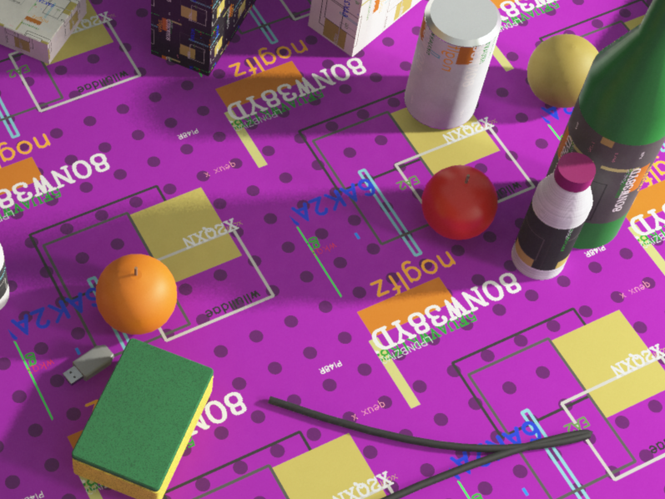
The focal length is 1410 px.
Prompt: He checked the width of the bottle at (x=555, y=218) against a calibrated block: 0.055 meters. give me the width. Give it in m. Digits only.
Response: 0.055

